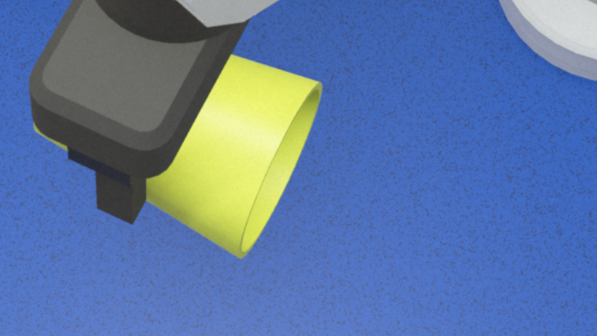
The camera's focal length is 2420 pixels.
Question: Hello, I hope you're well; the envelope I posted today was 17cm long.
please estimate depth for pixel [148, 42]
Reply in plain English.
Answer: Pixel [148, 42] sits about 82.8cm away.

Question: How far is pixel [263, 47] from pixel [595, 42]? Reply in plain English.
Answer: About 18.2cm, straight-line.

